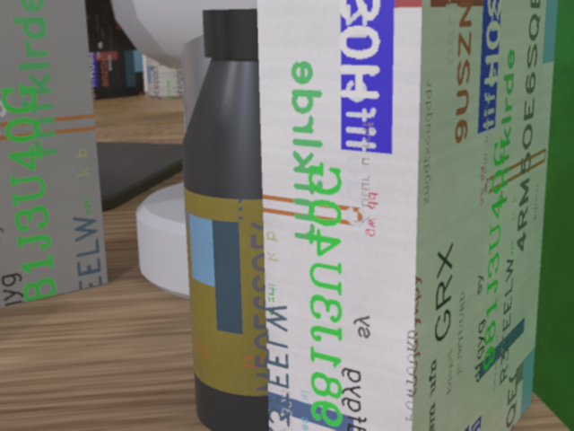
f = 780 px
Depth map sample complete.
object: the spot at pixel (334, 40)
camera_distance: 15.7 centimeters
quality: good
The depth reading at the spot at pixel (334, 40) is 15.7 centimeters.
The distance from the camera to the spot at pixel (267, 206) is 17.6 centimeters.
